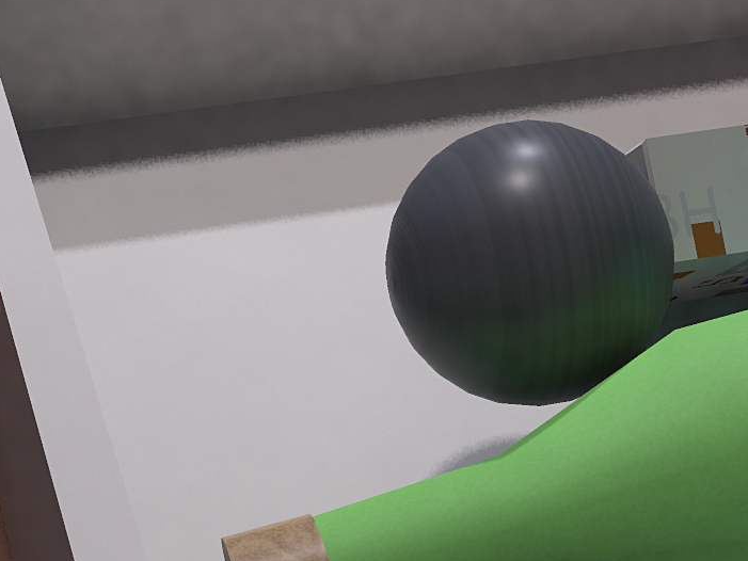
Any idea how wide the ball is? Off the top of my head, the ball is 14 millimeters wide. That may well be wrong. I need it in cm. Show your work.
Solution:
Depth ≈ 52.2 cm
Edge pixels: (411, 344), (645, 178)
Span in pixels = √((645 - 411)² + (344 - 178)²) = 287 px
Focal length ≈ 2690 px
Physical span = depth × span in pixels / focal length = 52.2 × 287 / 2690 = 5.6 cm
